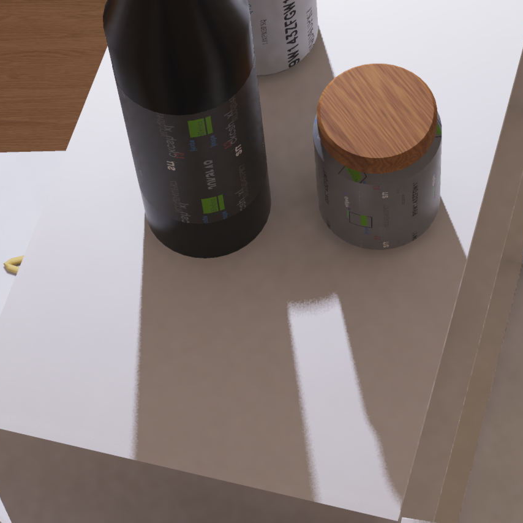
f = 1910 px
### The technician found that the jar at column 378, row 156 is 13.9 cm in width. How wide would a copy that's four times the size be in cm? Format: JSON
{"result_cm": 55.6}

